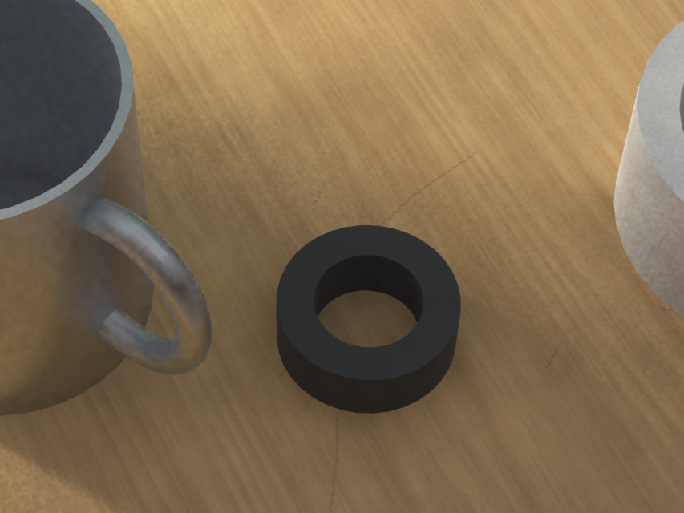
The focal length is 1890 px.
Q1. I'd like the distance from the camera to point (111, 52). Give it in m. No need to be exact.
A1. Approximately 0.51 m

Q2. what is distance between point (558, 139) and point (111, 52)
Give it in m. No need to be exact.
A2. Approximately 0.17 m

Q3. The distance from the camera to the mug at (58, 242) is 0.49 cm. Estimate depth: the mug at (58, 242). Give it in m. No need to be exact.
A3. It looks closer to 0.49 m, so I'd double-check that 0.49 cm.

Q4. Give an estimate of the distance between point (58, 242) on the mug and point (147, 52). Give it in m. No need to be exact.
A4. Approximately 0.15 m

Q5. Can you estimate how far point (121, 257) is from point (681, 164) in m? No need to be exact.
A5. Approximately 0.16 m

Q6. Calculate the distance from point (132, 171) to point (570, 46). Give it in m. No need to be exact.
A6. Approximately 0.19 m

